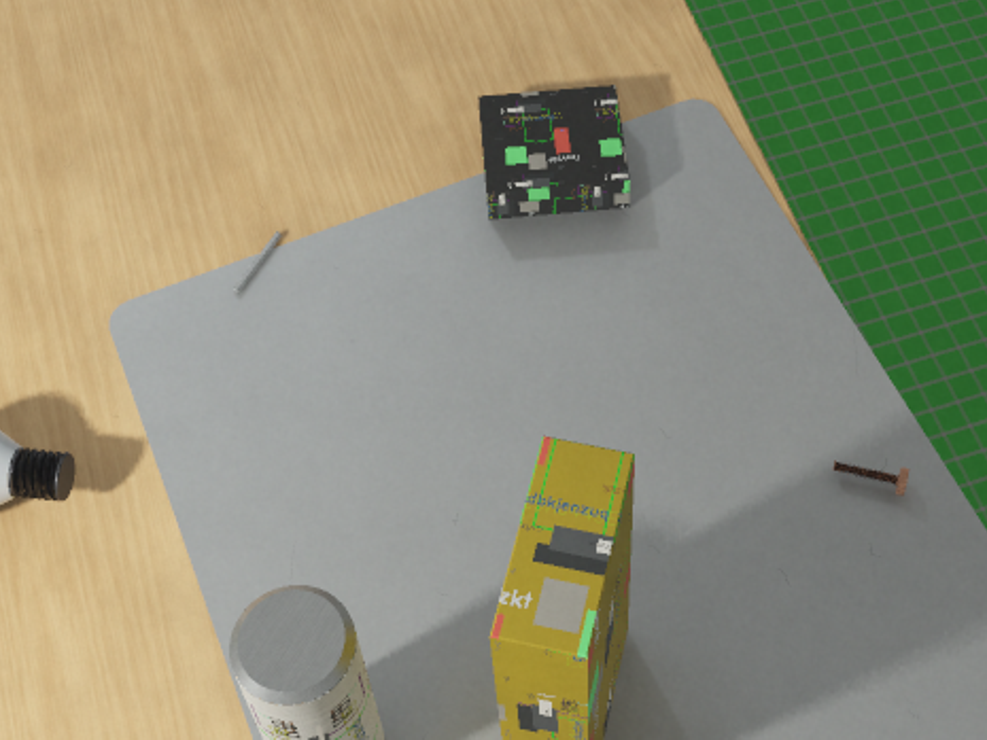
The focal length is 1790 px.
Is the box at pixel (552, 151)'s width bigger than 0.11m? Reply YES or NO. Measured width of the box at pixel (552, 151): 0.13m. YES
